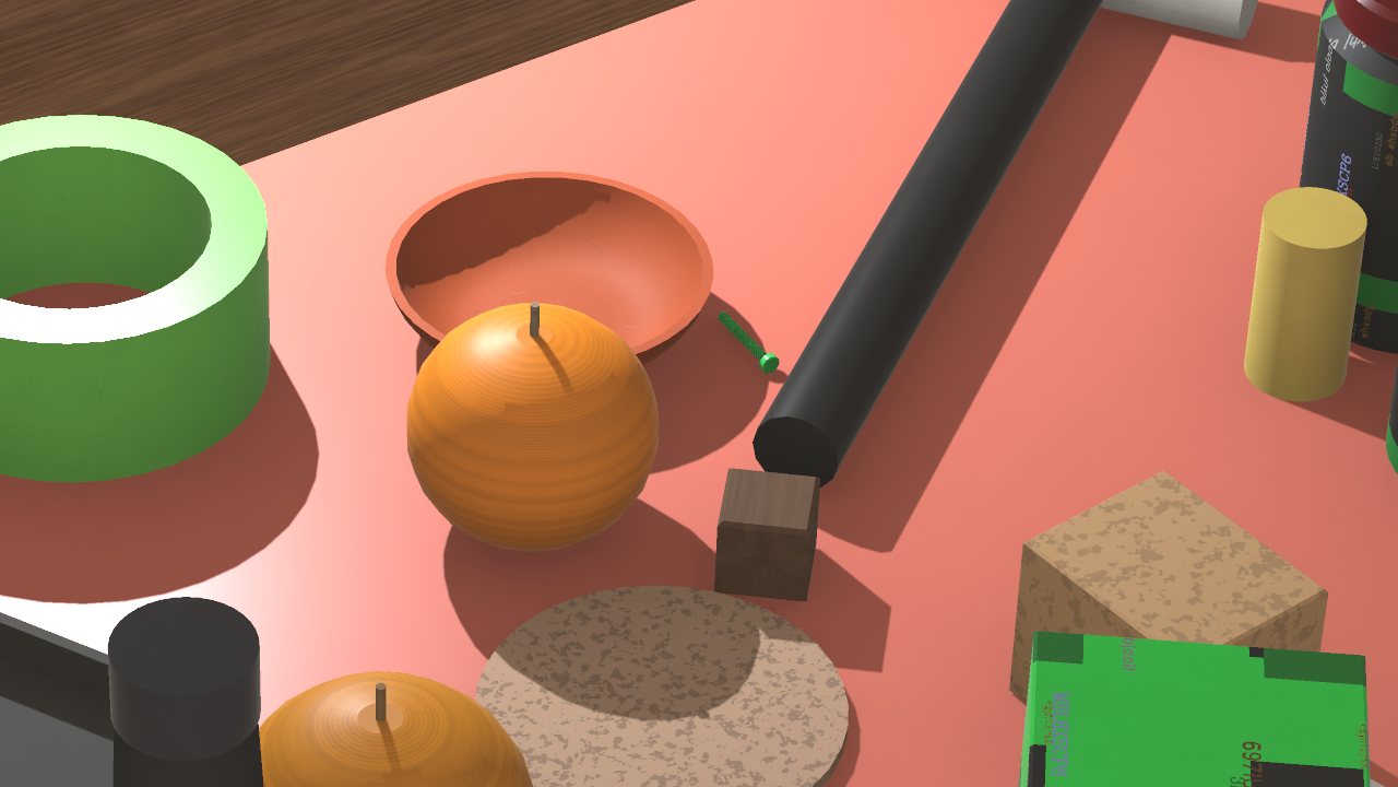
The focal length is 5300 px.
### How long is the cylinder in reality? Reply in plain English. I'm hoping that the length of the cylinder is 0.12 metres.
Around 0.06 metres long.

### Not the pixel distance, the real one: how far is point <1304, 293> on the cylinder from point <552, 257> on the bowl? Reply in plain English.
I'd say 0.22 metres.

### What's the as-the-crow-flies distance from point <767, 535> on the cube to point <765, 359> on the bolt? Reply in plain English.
approx 0.1 metres

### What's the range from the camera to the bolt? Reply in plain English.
Looks like 1.5 metres.

